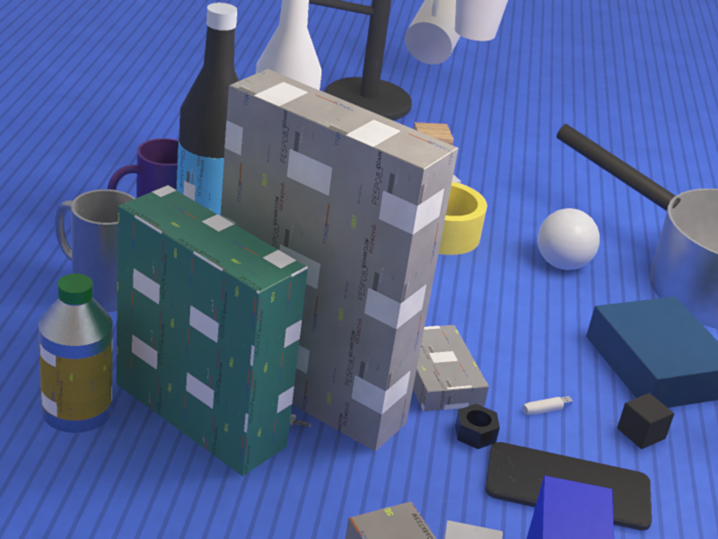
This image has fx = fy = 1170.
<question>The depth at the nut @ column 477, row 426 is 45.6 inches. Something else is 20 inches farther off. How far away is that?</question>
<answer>65.6 inches</answer>
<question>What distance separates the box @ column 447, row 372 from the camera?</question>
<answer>Approx. 46.5 inches</answer>
